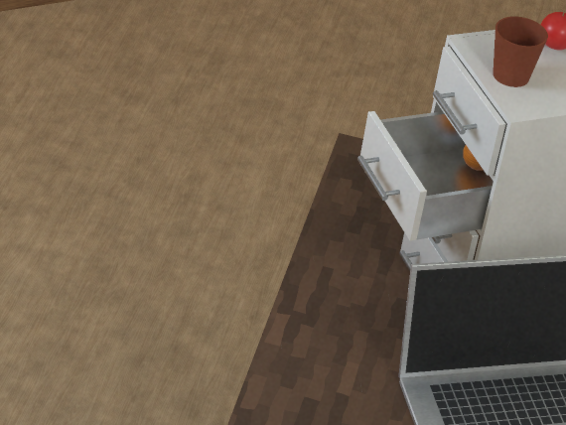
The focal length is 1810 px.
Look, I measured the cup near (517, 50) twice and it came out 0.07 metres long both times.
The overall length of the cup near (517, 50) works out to 0.07 metres.
